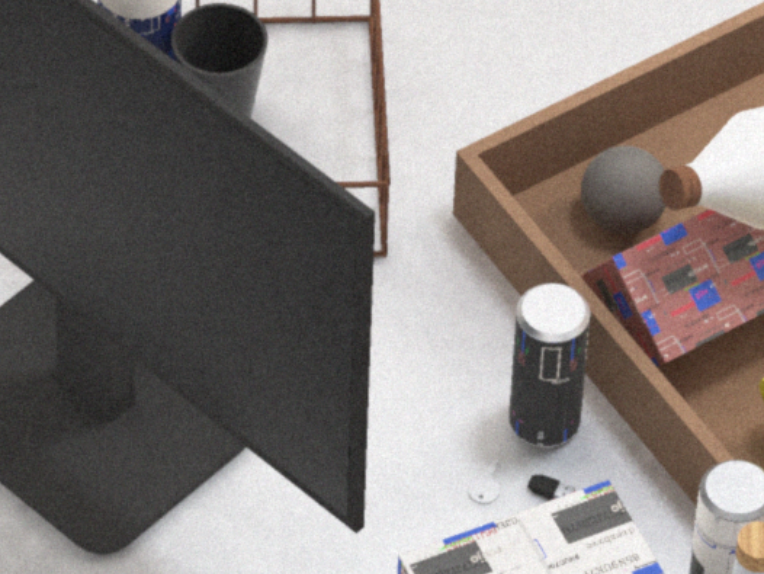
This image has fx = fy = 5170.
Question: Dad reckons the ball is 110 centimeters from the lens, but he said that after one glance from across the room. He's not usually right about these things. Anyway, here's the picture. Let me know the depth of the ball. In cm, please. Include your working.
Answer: Physical size ≈ 5.8 cm
Edge pixels: (581, 191), (658, 188)
Size in pixels = √((658 - 581)² + (191 - 188)²) = 77 px
Distance = focal length × physical size / size in pixels = 5170 × 5.8 / 77 = 389.4 cm
